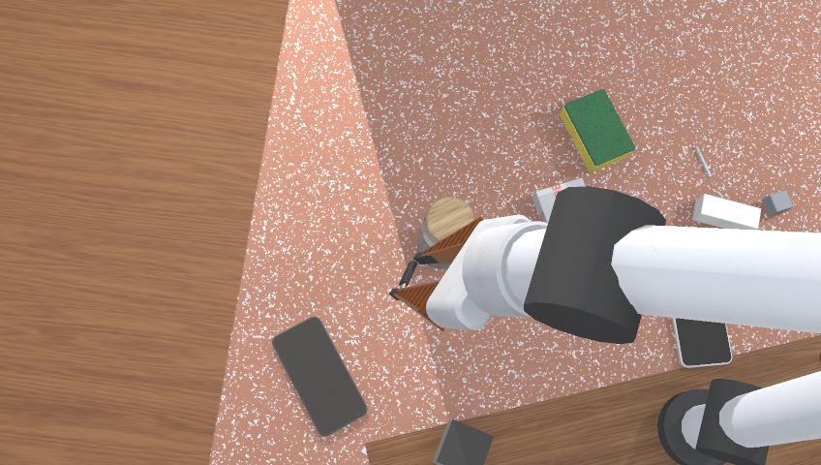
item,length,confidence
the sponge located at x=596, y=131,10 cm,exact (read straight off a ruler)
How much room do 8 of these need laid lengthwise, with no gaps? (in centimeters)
80 cm

